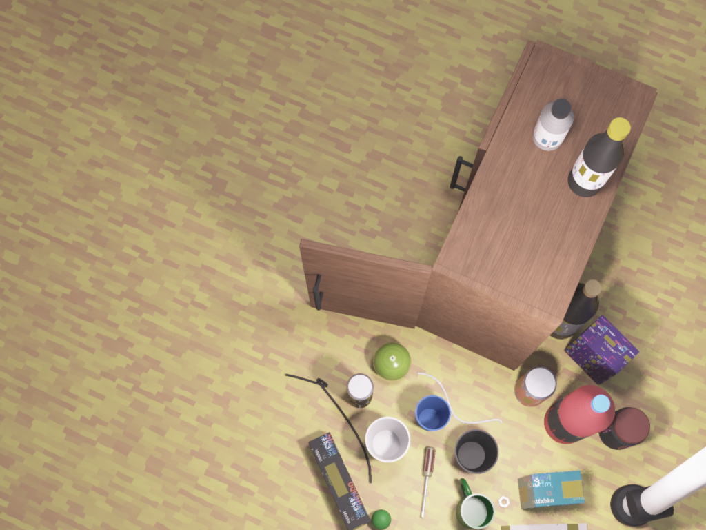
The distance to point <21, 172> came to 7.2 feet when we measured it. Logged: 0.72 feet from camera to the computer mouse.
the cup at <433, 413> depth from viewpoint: 6.7 feet
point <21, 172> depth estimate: 7.2 feet
